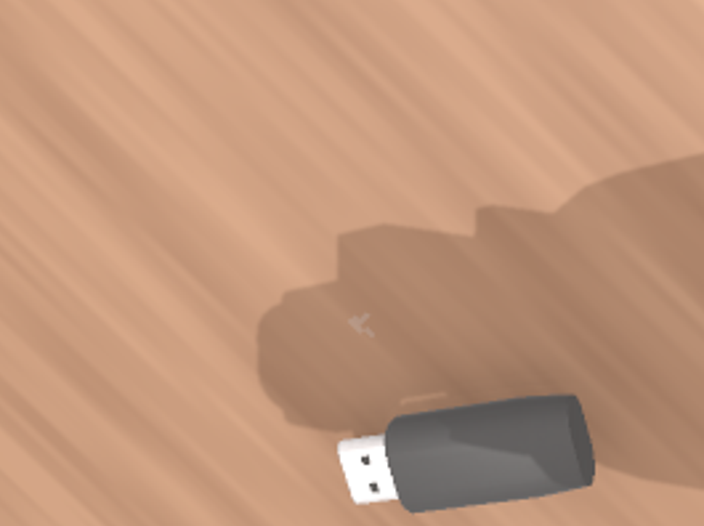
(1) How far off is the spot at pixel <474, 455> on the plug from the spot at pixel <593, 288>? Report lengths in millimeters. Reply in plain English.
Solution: 23 mm or so.
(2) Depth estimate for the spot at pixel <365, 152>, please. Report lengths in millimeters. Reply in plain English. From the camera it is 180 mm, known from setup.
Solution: 180 mm.
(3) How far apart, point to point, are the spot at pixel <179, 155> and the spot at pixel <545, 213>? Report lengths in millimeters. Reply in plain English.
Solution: 45 mm
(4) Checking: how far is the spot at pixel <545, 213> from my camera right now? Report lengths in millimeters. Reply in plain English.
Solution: That's 176 mm.
